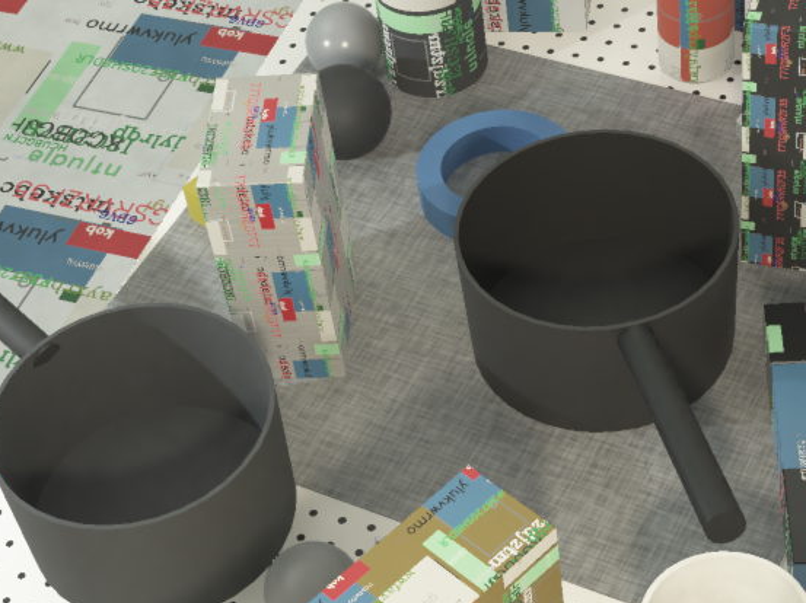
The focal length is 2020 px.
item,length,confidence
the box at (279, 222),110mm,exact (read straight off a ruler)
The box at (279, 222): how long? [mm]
110mm
